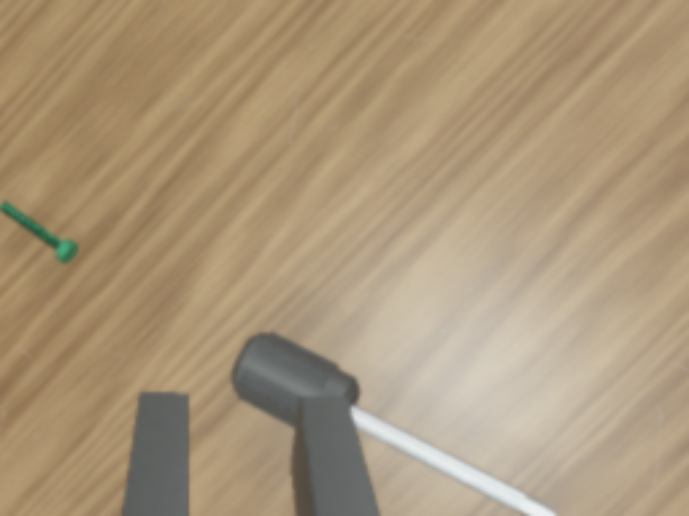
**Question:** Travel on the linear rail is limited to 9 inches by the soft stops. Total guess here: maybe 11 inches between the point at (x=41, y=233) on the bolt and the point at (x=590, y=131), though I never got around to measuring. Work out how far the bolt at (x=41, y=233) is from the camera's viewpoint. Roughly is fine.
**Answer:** 14 inches.

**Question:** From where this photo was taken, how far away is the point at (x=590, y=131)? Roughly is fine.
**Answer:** 13 inches.

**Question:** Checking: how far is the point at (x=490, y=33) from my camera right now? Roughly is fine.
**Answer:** 14 inches.

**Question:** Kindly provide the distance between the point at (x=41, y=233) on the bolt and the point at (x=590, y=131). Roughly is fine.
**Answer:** 8 inches.

